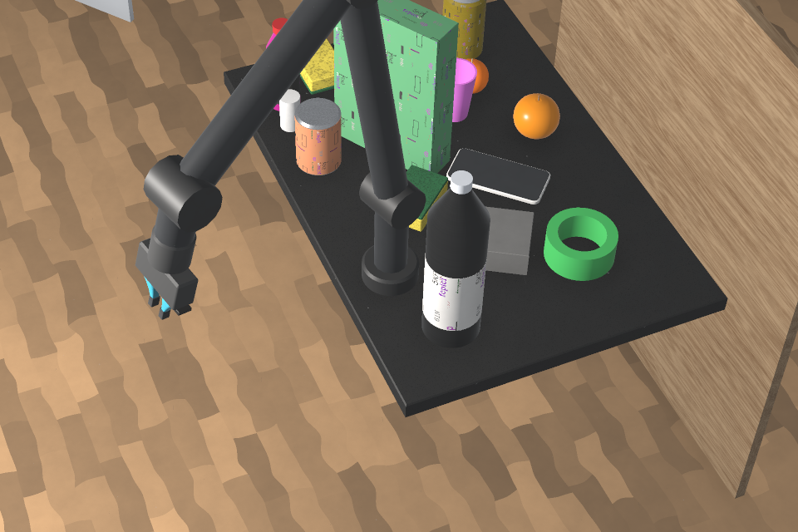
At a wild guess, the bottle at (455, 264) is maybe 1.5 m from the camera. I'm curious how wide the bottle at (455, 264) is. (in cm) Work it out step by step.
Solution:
Distance ≈ 226.8 cm
Opposite edges: (425, 257), (486, 261)
Apparent size = √((486 − 425)² + (261 − 257)²) = 61 px
Focal length ≈ 1610 px
Real size = distance × apparent size ÷ focal length = 226.8 × 61 ÷ 1610 = 8.6 cm
